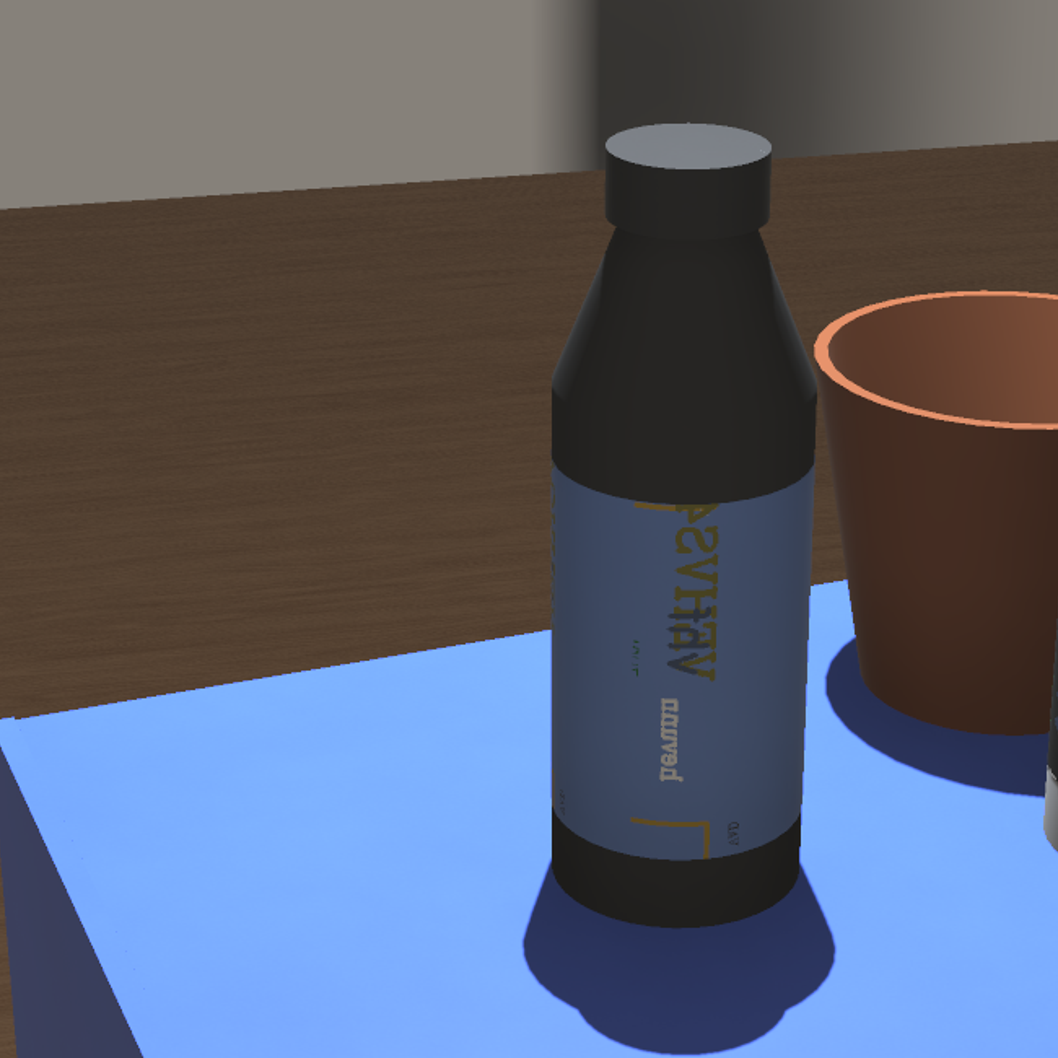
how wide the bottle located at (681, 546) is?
About 48 mm.
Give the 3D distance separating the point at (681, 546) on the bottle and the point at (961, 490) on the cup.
About 97 mm.
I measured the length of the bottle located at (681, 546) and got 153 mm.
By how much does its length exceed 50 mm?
103 mm.
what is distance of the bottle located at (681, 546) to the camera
About 530 mm.
